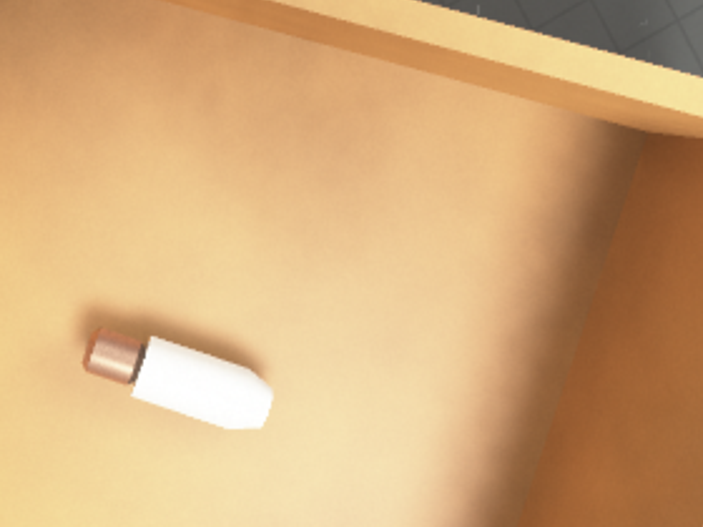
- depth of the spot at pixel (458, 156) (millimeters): 242
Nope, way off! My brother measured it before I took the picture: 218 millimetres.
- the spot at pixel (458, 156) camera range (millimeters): 218
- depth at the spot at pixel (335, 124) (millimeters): 212
